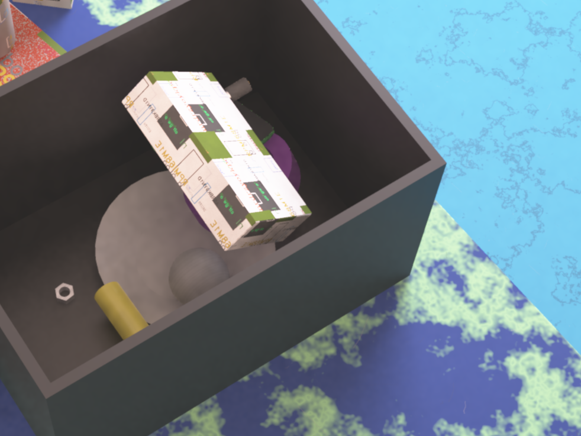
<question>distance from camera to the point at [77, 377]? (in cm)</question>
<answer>roughly 108.1cm</answer>
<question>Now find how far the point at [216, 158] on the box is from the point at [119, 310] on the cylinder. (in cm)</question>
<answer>roughly 19.3cm</answer>
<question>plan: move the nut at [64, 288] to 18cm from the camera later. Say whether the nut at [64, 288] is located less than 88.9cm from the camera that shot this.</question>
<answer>no</answer>
